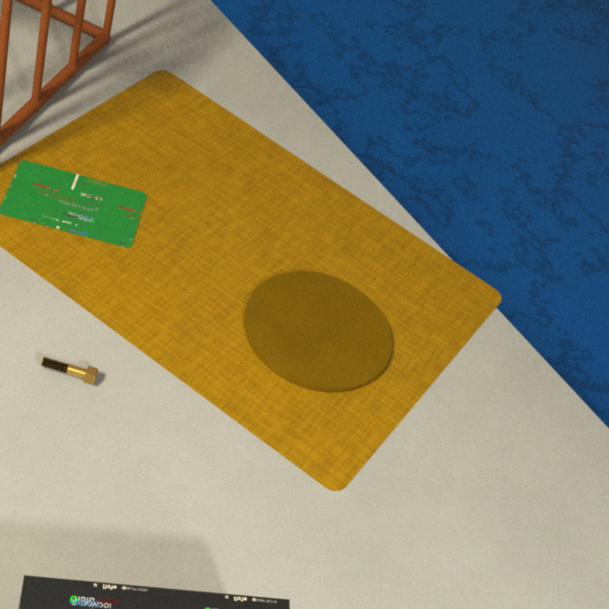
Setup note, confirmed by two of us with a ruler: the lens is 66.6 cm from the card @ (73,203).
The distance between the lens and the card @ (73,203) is 66.6 cm.
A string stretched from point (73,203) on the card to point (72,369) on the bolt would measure 12.7 cm.
